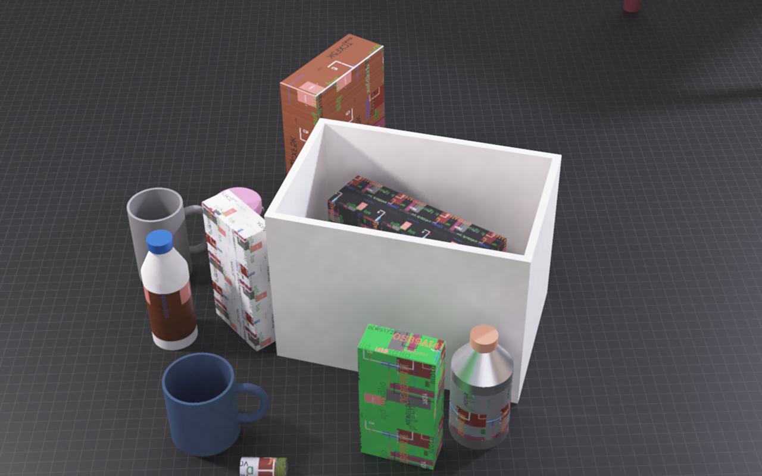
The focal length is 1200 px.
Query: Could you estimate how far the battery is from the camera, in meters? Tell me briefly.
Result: Estimated at 1.31 meters.
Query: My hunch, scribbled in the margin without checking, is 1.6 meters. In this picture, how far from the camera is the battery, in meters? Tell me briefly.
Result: 1.31 meters from the camera.
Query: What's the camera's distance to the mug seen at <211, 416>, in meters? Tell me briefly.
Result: The depth is 1.32 meters.
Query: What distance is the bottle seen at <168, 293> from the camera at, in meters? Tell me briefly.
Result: The camera is 1.42 meters from the bottle seen at <168, 293>.
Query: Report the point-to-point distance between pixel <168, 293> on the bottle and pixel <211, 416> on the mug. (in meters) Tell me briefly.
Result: I get 0.18 meters.
